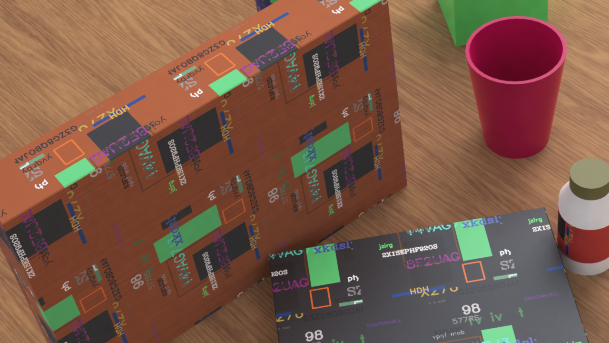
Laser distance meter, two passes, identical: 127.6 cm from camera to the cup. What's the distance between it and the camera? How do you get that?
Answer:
Distance ≈ 127.6 cm, as given
Answer: 127.6 cm
